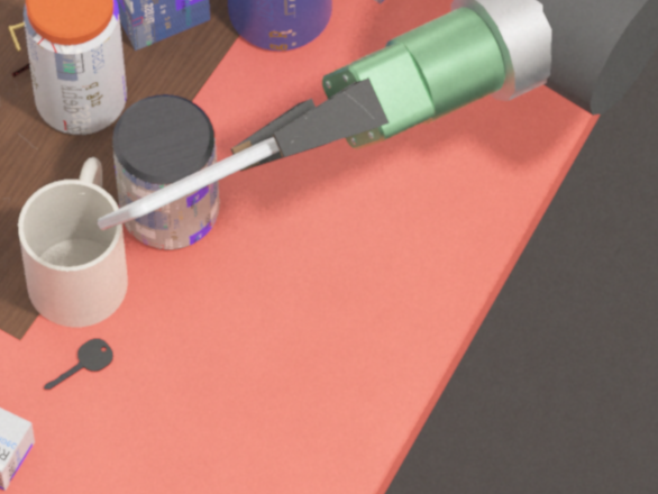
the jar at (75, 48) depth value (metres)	3.1
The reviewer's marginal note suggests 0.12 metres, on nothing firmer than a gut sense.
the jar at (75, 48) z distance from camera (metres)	3.1
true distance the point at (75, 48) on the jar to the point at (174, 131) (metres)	0.09
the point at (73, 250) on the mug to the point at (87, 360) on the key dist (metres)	0.09
